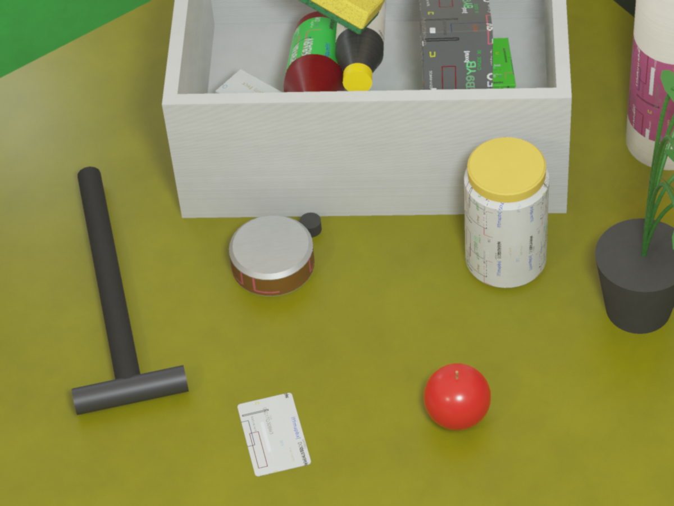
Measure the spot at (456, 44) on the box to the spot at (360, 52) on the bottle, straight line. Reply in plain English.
roughly 0.4 ft
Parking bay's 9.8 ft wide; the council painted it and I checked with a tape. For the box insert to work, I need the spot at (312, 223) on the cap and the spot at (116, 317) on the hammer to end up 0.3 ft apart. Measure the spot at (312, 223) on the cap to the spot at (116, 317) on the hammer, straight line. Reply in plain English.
My estimate is 0.7 ft.
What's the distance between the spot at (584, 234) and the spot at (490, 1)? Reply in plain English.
That's roughly 1.1 ft.
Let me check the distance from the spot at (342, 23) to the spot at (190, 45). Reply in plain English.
About 0.5 ft.
